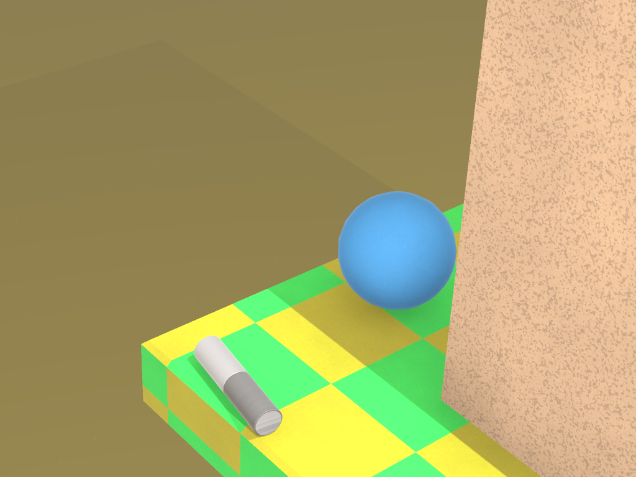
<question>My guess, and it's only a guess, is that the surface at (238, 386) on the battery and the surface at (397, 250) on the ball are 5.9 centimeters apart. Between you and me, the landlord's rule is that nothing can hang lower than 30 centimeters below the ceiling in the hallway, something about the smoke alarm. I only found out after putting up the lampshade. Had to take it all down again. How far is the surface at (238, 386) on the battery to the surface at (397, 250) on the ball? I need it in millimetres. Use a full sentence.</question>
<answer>A straight line from the surface at (238, 386) on the battery to the surface at (397, 250) on the ball would be 75 millimetres long.</answer>
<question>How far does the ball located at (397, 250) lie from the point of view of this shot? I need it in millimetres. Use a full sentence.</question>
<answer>The range from the camera to the ball located at (397, 250) is 486 millimetres.</answer>
